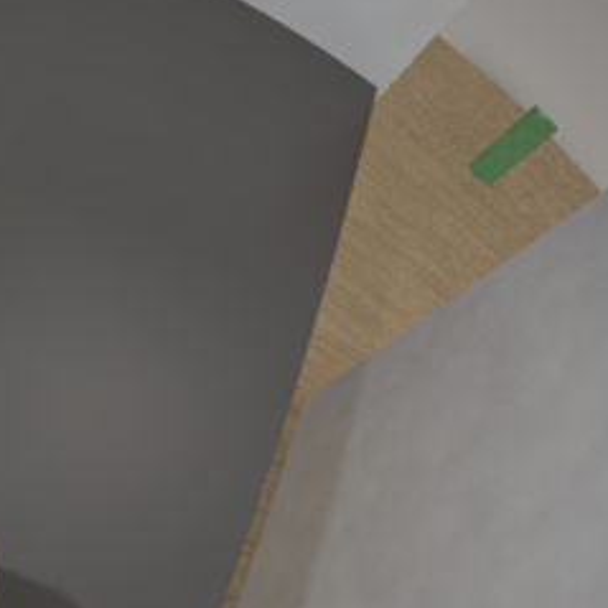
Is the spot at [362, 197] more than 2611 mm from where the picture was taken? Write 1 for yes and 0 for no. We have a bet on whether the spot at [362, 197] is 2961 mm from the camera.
0
